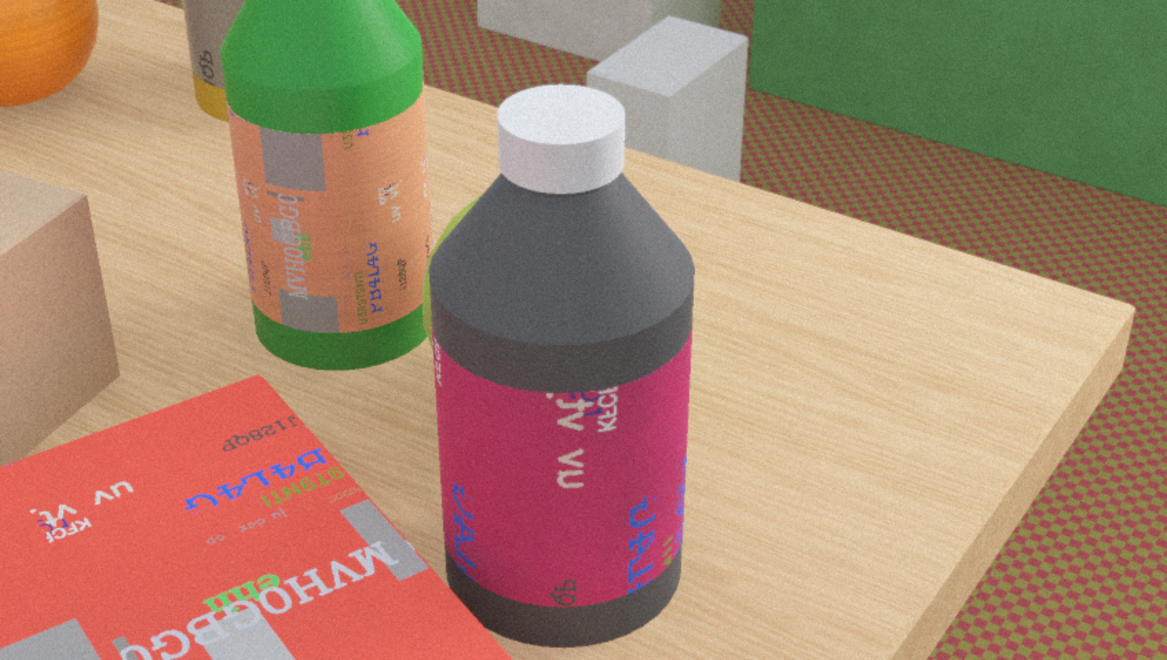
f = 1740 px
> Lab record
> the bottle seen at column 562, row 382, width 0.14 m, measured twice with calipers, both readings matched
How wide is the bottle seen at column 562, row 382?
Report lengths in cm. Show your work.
Physical size ≈ 14.0 cm (as stated)
Answer: 14.0 cm
